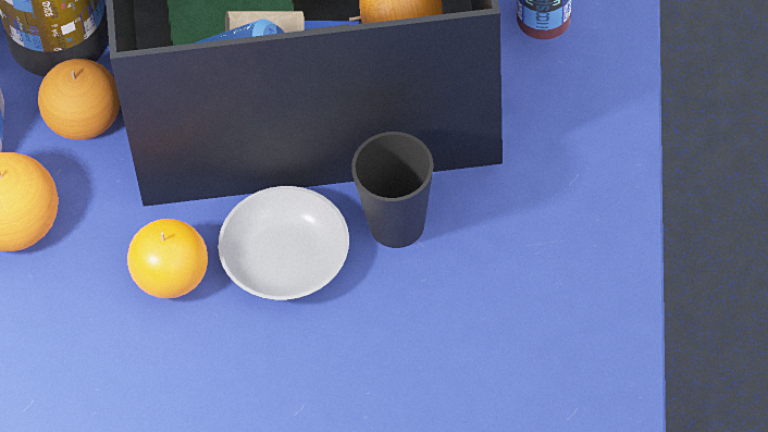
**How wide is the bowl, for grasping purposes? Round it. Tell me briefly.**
11 cm

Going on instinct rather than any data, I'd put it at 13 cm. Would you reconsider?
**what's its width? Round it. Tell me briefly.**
About 11 cm.

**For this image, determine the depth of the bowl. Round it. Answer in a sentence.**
I'd say 234 cm.

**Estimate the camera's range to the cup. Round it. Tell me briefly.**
About 234 cm.

